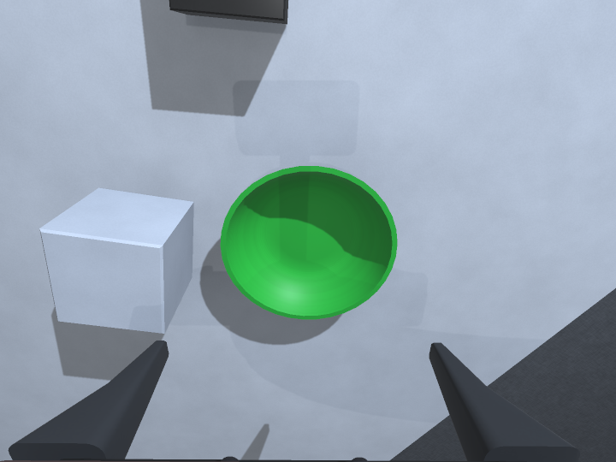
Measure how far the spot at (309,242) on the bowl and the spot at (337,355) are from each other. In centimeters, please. The 3D distance between the spot at (309,242) on the bowl and the spot at (337,355) comes to 10.6 centimeters.
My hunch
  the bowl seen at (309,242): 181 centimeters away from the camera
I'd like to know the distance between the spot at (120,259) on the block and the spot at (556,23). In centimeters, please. The direct distance between the spot at (120,259) on the block and the spot at (556,23) works out to 24.6 centimeters.
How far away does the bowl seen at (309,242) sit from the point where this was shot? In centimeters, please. The bowl seen at (309,242) sits 23.1 centimeters from the camera.
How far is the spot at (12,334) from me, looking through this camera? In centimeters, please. The depth at the spot at (12,334) is 27 centimeters.
